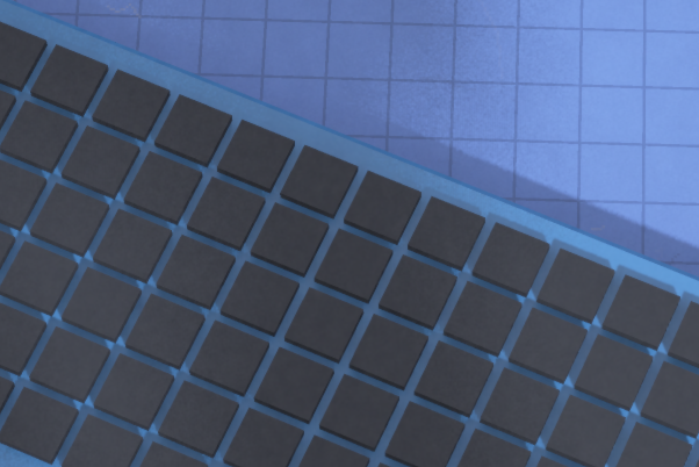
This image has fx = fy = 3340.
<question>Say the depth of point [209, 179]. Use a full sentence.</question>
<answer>The distance between the lens and point [209, 179] is 0.914 m.</answer>
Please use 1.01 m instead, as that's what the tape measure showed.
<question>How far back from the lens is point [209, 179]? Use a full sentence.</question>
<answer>The z-distance from the camera to point [209, 179] is 1.01 m.</answer>
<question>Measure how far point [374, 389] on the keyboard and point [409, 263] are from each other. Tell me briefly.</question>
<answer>Straight-line distance, point [374, 389] on the keyboard to point [409, 263]: 0.042 m.</answer>
